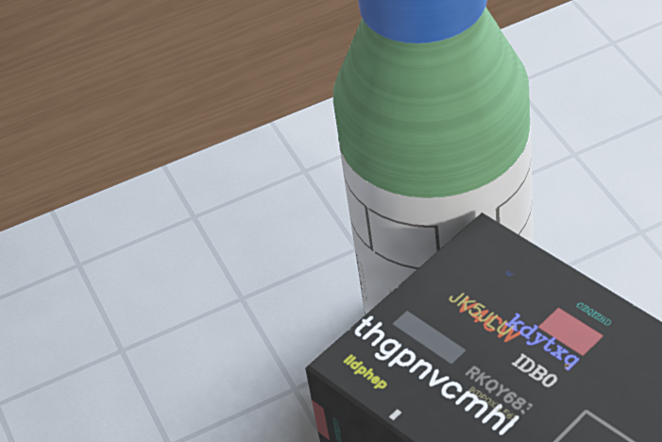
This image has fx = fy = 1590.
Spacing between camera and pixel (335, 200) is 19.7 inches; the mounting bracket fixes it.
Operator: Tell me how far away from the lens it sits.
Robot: 19.7 inches.
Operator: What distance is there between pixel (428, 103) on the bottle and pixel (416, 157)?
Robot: 0.5 inches.
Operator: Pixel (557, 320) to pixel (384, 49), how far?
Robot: 2.9 inches.
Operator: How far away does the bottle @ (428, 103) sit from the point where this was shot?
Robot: 14.6 inches.
